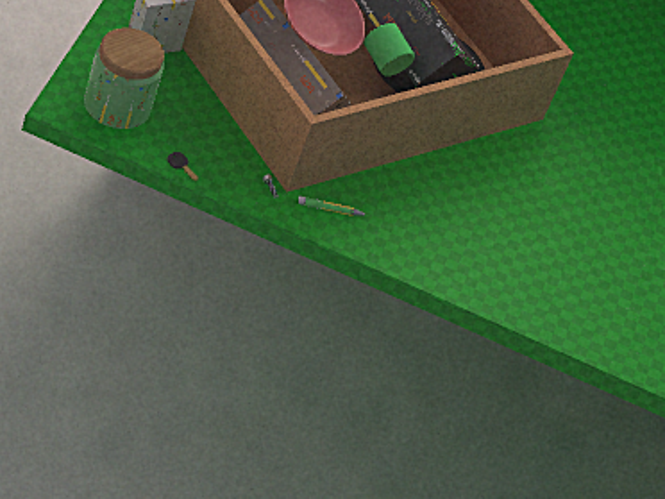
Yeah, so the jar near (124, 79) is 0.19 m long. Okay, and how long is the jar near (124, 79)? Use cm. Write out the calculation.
Real size = 19.0 cm (your figure)
No estimate is needed, so the answer is 19.0 cm.
